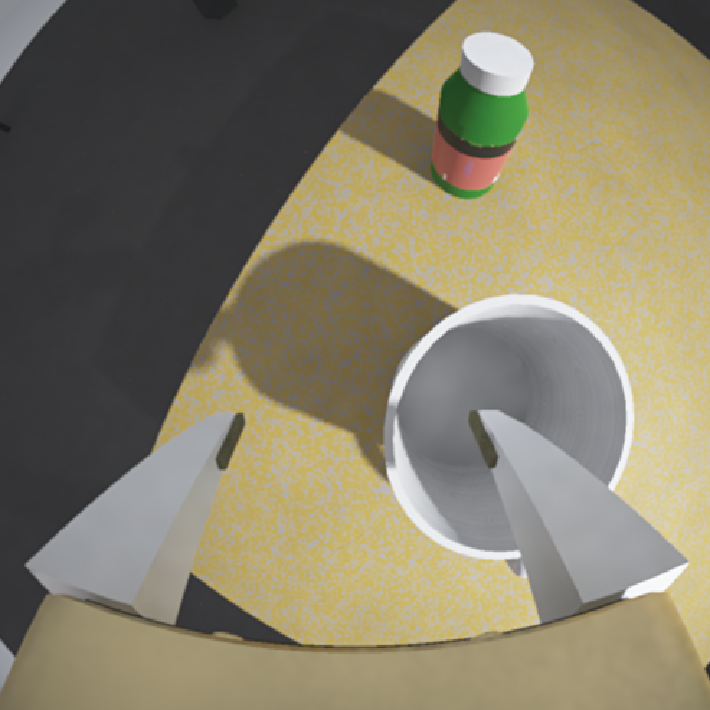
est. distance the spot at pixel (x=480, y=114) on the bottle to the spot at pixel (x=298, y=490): 239 millimeters
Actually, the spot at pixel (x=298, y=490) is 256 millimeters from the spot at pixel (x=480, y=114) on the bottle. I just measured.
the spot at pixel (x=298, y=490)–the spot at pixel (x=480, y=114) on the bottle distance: 256 millimeters
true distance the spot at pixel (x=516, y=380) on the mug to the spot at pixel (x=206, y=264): 1202 millimeters
